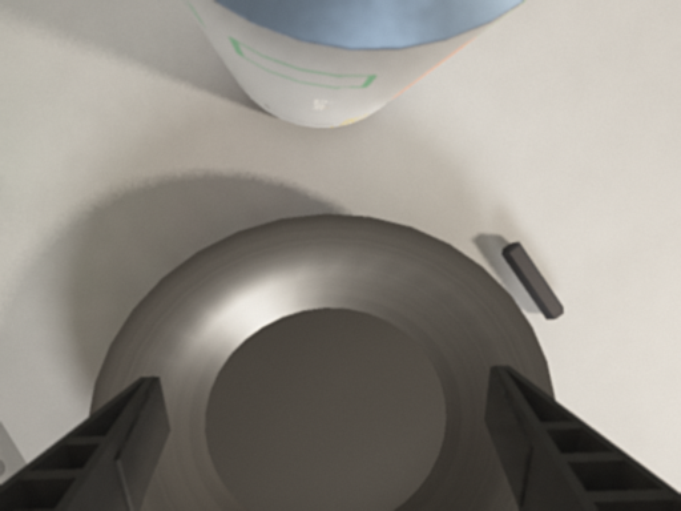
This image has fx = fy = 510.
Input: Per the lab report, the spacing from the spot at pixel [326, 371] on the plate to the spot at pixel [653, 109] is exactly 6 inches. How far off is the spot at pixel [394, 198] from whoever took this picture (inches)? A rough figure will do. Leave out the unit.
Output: 7
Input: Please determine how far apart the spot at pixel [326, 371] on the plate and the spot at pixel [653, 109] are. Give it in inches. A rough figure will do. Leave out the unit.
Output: 6
